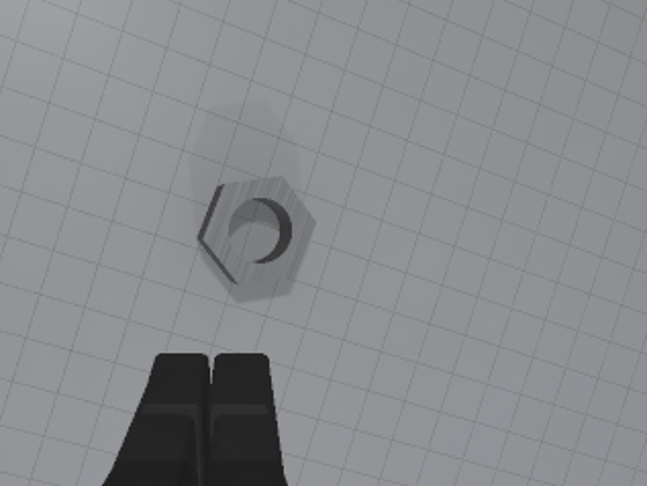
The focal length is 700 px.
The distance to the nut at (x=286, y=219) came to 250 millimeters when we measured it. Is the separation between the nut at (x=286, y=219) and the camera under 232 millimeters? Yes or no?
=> No
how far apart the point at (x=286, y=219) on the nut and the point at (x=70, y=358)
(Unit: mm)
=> 92 millimeters
